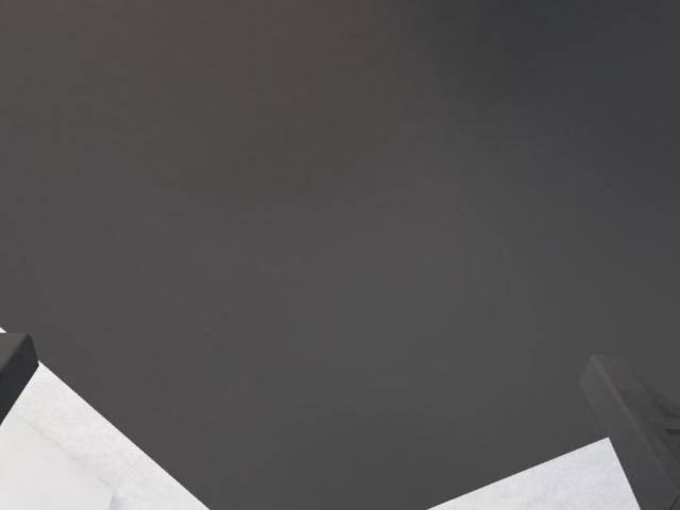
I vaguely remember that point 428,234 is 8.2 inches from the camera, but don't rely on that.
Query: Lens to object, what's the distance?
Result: 7 inches
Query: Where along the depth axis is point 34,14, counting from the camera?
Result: 5.4 inches
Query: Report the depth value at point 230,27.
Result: 5.6 inches
